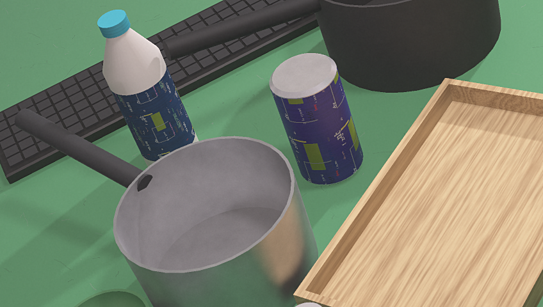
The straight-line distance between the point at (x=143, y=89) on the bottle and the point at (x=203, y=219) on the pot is 5.7 inches.
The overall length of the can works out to 5.2 inches.
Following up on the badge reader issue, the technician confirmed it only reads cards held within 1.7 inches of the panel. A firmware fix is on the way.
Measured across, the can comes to 2.5 inches.
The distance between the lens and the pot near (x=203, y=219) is 43.1 inches.
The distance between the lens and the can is 40.4 inches.
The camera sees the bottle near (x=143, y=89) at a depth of 43.5 inches.
